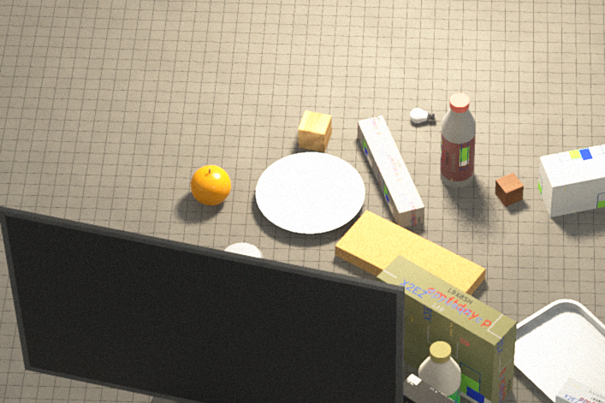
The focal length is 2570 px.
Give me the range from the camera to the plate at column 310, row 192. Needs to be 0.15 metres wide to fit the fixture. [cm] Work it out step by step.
Real size ≈ 16.9 cm
Opposite edges: (256, 192), (364, 192)
Size in pixels = 364 − 256 = 108 px
Depth = focal length × real size ÷ size in pixels = 2570 × 16.9 ÷ 108 = 402.2 cm
